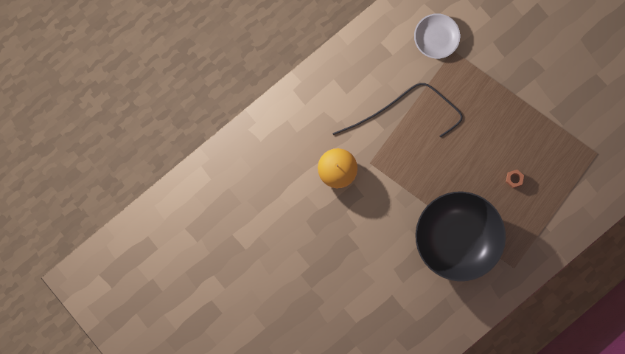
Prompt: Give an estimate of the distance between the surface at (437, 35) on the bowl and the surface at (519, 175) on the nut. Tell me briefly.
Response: 0.33m

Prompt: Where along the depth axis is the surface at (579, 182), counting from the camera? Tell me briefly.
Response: Maybe 2.72m.

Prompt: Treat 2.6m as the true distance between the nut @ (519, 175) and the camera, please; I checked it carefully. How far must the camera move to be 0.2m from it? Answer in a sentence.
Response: That would be 2.4m.

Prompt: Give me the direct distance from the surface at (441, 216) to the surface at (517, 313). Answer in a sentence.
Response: It comes to 0.96m.

